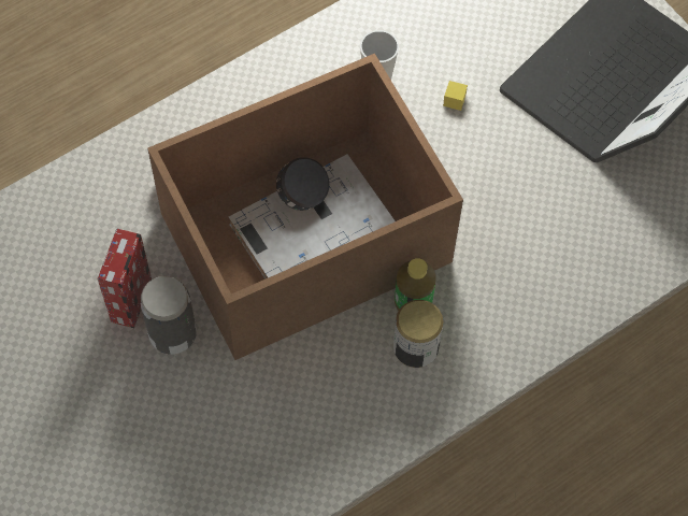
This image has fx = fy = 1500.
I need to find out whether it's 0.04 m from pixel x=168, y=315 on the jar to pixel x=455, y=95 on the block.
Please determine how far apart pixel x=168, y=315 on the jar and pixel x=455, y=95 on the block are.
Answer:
Approximately 0.67 m
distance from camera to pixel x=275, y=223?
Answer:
Approximately 2.5 m
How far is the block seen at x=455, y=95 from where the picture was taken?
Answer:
Approximately 2.62 m
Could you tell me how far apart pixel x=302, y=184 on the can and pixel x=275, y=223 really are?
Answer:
Approximately 0.08 m
